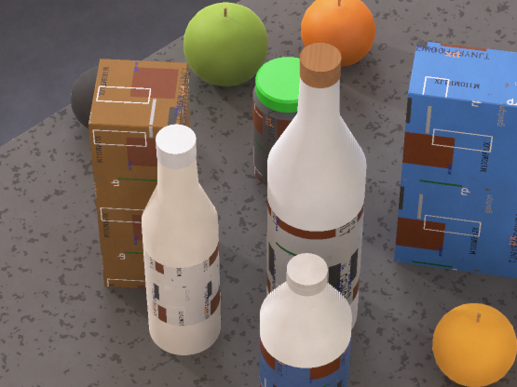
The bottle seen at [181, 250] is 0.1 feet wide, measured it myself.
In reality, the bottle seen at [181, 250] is 0.1 feet wide.
